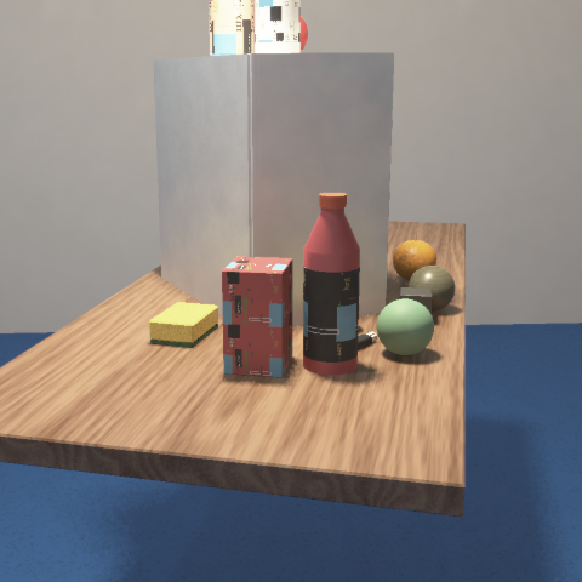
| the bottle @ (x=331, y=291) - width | 5.9 centimetres |
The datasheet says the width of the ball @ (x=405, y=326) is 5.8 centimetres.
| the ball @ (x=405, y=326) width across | 5.8 centimetres |
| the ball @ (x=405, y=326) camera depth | 86.7 centimetres |
